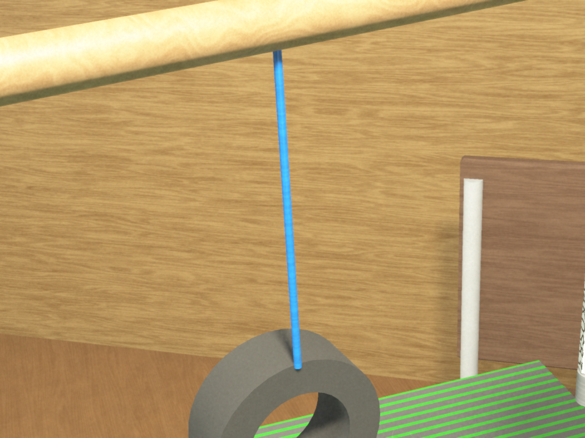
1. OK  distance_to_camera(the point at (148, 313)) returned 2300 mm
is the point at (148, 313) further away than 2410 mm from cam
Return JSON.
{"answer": false}
